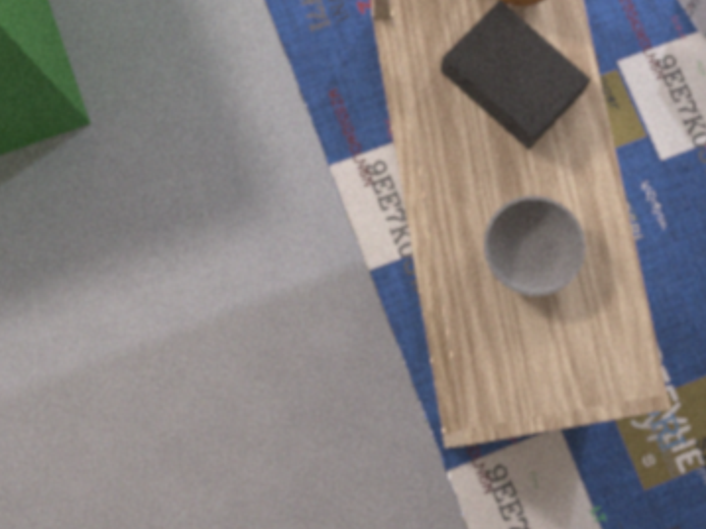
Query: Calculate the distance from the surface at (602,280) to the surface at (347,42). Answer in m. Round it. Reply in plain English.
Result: My estimate is 0.52 m.
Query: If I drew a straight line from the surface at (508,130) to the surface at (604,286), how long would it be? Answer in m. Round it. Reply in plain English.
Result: They're about 0.15 m apart.
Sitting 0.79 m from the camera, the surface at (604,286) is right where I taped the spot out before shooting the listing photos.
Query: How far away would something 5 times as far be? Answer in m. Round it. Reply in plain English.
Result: Going by the figure you gave, it's 3.95 m.
